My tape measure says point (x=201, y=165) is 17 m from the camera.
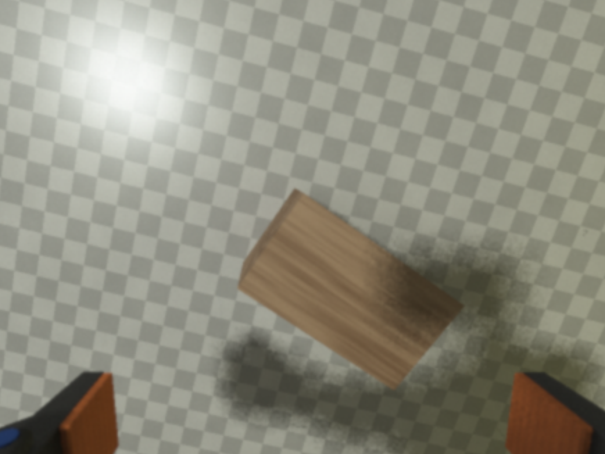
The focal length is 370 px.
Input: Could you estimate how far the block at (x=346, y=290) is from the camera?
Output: I'd say 14.1 cm.
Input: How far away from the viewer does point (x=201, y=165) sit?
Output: It looks closer to 16.8 cm, so I'd double-check that 17 m.
